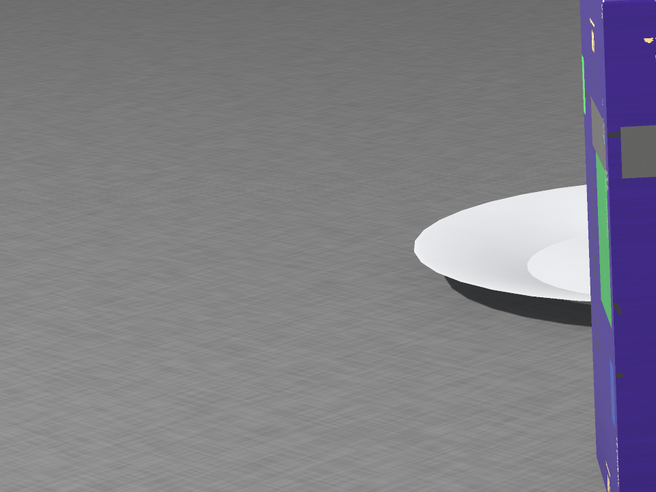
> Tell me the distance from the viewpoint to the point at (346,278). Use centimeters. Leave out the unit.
124.7
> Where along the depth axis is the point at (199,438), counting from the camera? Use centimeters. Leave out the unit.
100.7
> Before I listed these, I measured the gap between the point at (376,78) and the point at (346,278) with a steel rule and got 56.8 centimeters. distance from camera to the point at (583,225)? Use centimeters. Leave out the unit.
126.5
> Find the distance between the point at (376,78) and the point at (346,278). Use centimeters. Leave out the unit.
56.8
